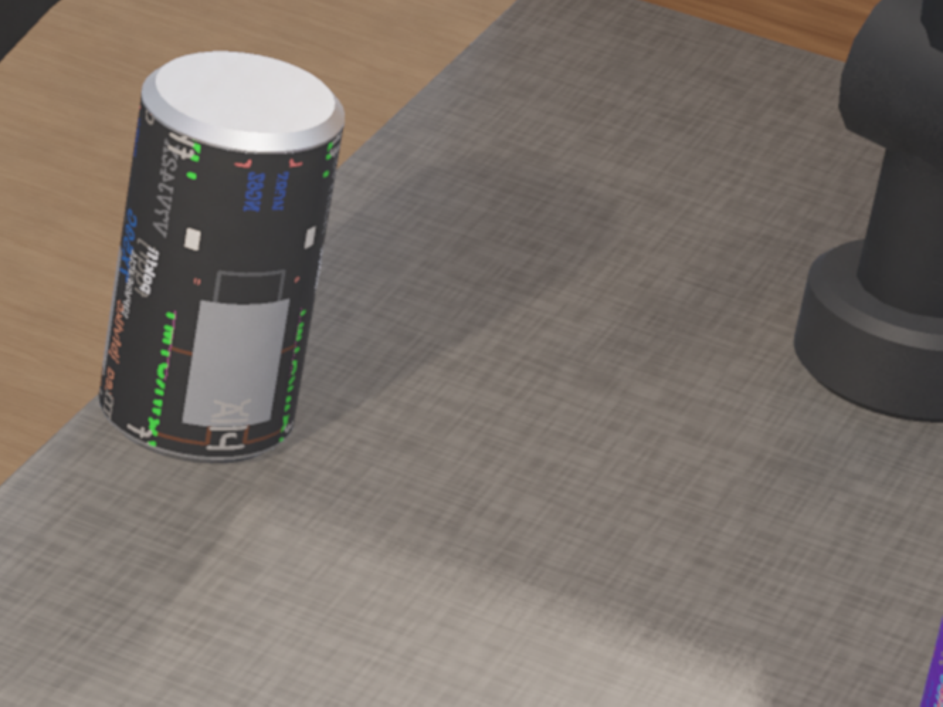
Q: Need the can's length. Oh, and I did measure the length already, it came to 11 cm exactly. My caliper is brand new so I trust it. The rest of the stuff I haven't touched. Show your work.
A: Real size ≈ 11.0 cm (from the question)
No estimate is needed, so the answer is 11.0 cm.
